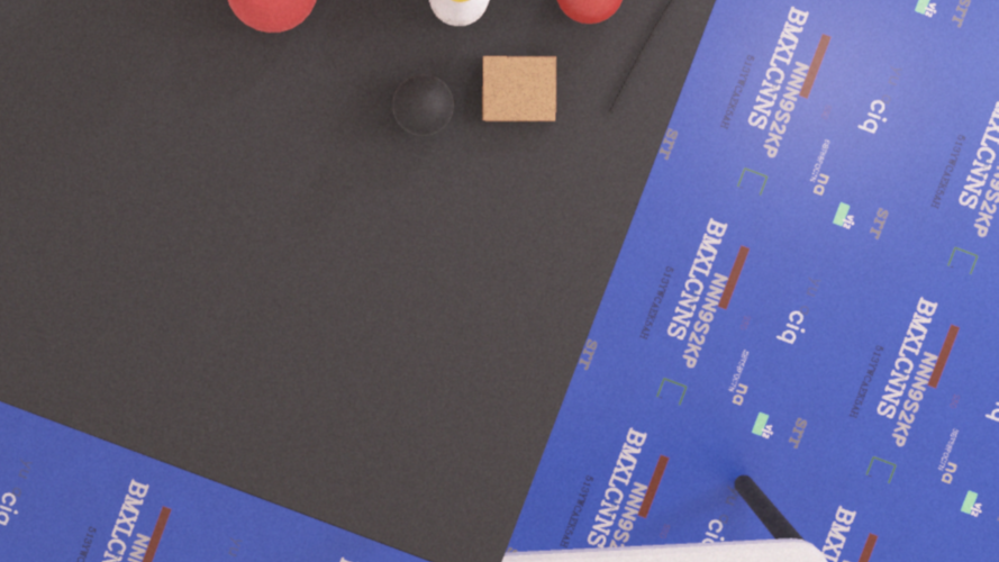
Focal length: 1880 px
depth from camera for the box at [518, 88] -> Roughly 5.7 ft.
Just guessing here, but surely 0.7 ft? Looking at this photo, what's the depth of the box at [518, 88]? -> Close to 5.7 ft.
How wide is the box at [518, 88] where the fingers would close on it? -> Probably around 0.2 ft.
